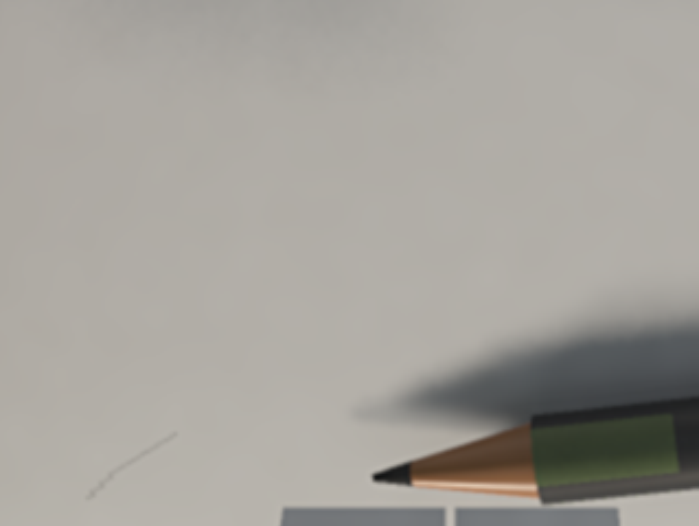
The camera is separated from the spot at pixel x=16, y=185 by 133 mm.
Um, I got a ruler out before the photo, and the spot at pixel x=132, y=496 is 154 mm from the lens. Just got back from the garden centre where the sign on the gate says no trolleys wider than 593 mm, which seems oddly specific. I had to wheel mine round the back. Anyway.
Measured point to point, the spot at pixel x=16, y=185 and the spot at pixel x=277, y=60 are 30 mm apart.
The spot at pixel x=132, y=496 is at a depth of 154 mm.
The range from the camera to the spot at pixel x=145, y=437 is 149 mm.
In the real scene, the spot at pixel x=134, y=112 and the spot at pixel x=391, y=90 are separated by 24 mm, point to point.
